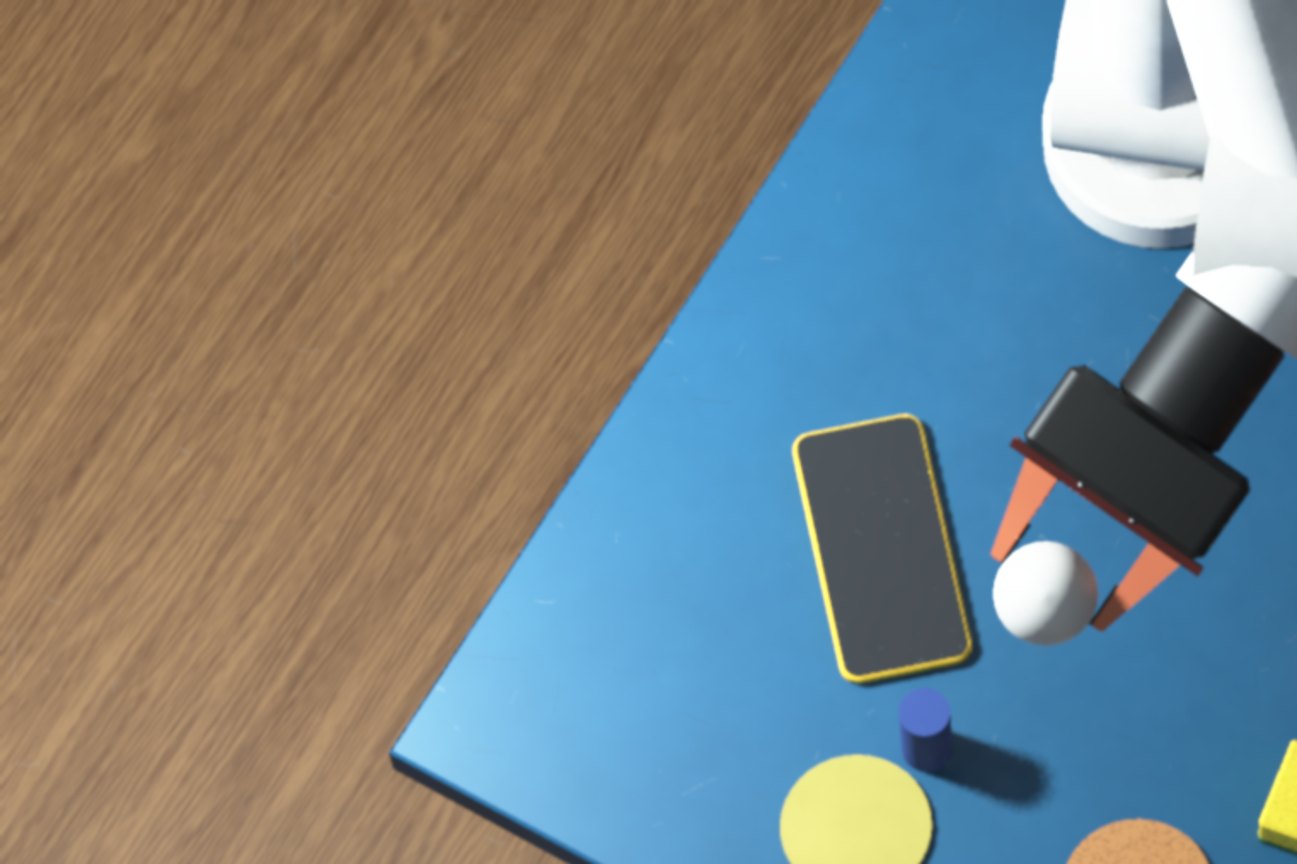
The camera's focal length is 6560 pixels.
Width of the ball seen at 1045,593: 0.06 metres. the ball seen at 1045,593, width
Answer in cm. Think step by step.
Real span ≈ 6.0 cm (from the question)
Answer: 6.0 cm
